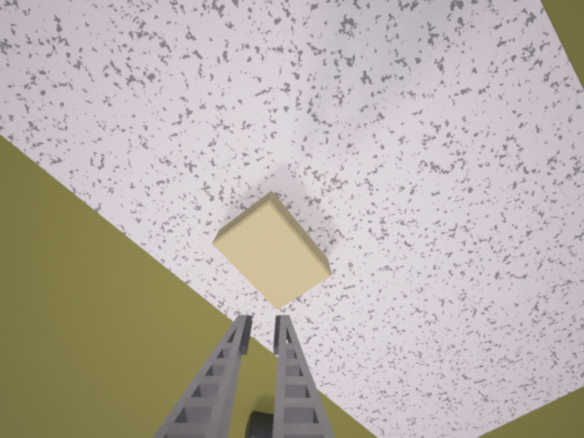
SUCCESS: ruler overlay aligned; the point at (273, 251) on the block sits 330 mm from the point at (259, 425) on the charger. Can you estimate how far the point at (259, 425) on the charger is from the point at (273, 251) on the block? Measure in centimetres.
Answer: 33cm
